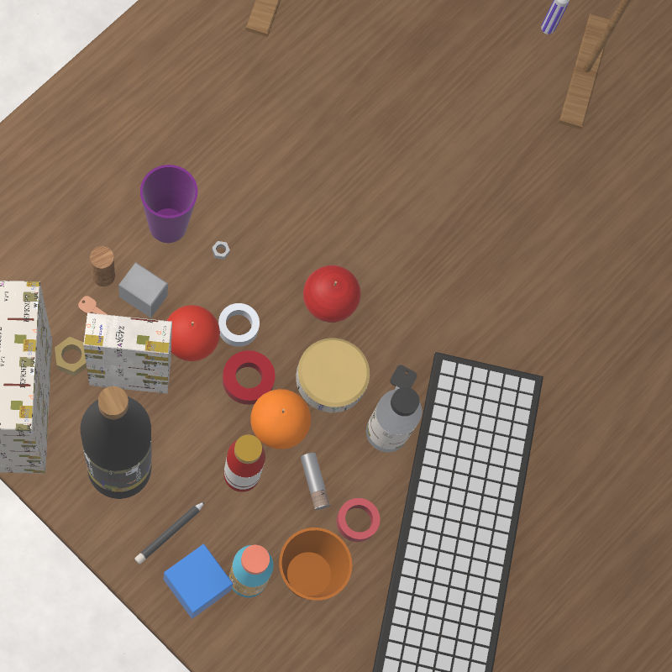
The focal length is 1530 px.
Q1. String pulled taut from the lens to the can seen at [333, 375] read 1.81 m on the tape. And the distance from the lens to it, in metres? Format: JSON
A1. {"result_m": 1.81}

